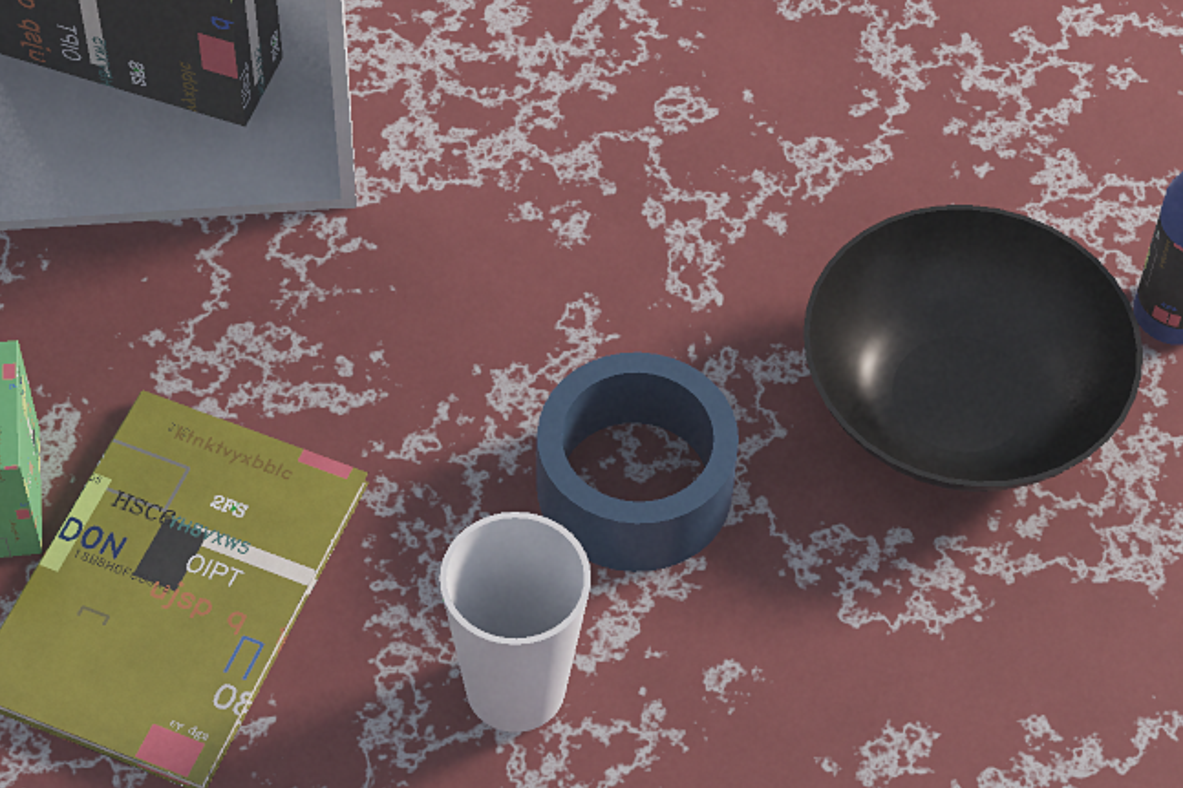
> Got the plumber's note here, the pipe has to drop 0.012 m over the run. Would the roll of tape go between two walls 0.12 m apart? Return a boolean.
true
